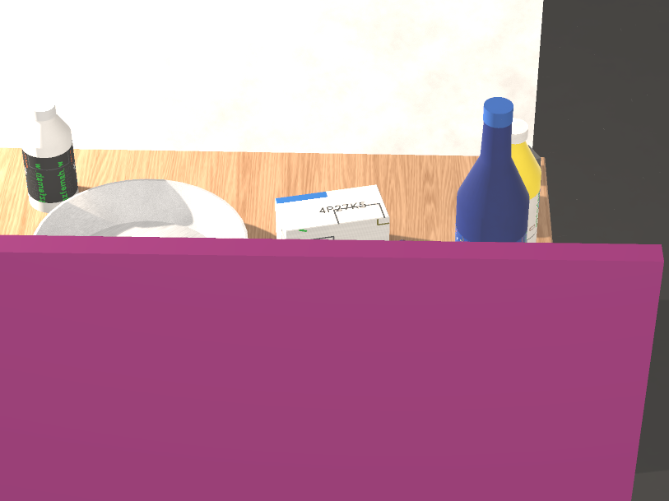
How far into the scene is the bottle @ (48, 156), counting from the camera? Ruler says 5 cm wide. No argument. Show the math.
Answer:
Real size = 5.0 cm (from the question)
Edge pixels: (23, 157), (72, 151)
Size in pixels = sqrt((72 - 23)^2 + (157 - 151)^2) = 49 px
Focal length ≈ 1910 px
Depth = focal length * real size / size in pixels = 1910 * 5.0 / 49 = 194.9 cm
